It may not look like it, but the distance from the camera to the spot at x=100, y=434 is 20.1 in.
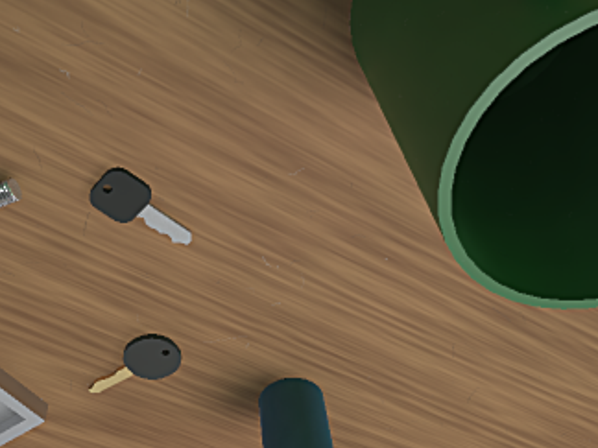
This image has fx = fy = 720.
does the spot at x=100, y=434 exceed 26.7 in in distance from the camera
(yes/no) no
